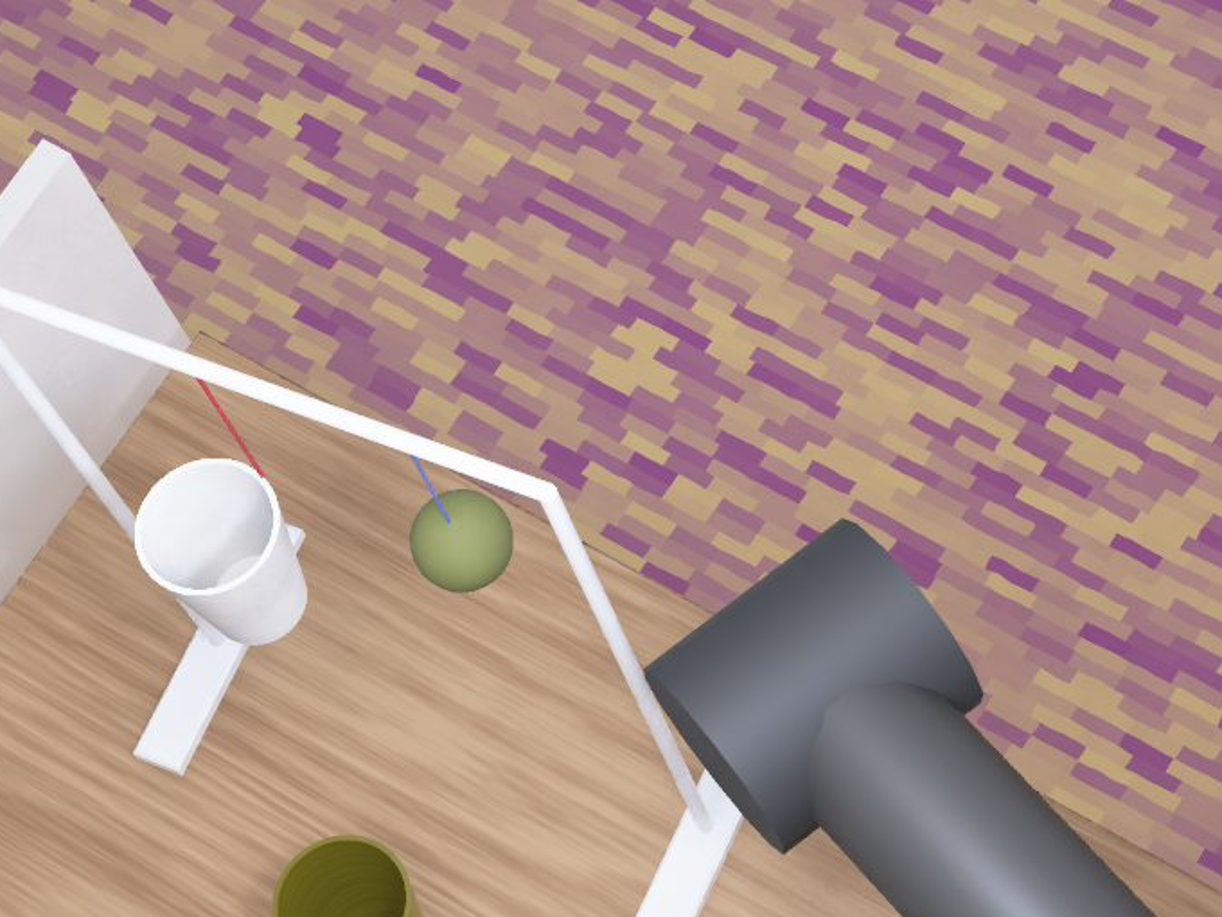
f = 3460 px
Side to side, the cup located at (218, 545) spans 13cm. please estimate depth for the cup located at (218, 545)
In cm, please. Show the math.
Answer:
Real span ≈ 13.0 cm (your figure)
Edge pixels: (160, 480), (299, 619)
Span in the image = √((299 - 160)² + (619 - 480)²) = 197 px
Distance from the camera = focal length · real span / span in the image = 3460 · 13.0 / 197 = 228.3 cm
